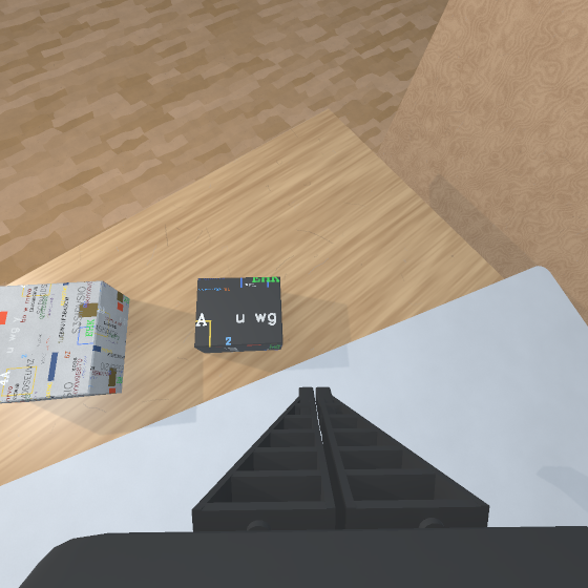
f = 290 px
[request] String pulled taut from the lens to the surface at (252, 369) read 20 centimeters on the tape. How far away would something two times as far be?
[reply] That comes to 40 centimeters.
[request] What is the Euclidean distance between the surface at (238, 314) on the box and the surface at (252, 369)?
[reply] I get 4.5 centimeters.
